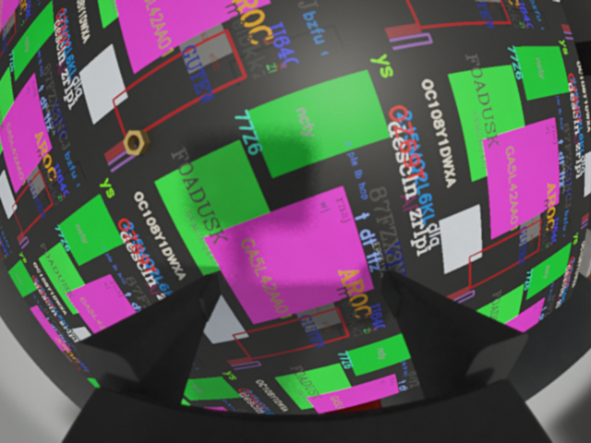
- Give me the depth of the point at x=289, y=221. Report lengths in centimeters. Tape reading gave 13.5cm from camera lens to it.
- 13.5cm
